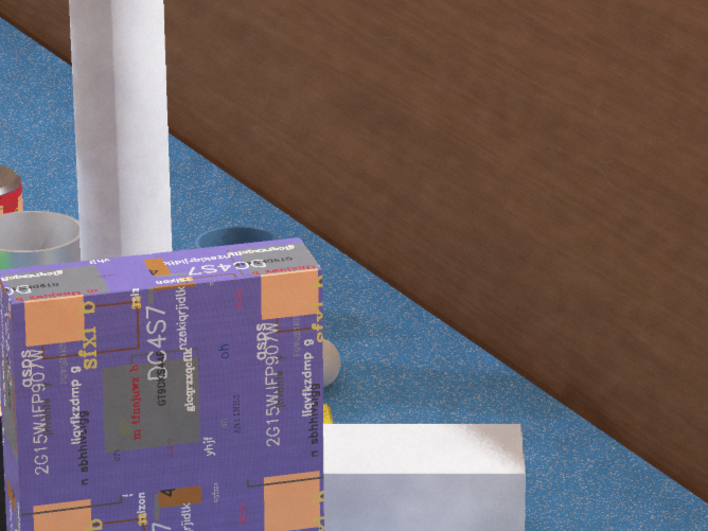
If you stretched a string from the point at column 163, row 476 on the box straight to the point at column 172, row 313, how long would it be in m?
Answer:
0.11 metres.
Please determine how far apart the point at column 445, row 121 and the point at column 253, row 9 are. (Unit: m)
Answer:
0.33 metres.
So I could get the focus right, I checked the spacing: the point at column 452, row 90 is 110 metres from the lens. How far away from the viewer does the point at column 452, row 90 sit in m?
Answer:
Roughly 2.84 metres. The 110 metres figure must have the wrong number or unit.
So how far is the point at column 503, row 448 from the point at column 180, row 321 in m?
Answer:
0.34 metres.
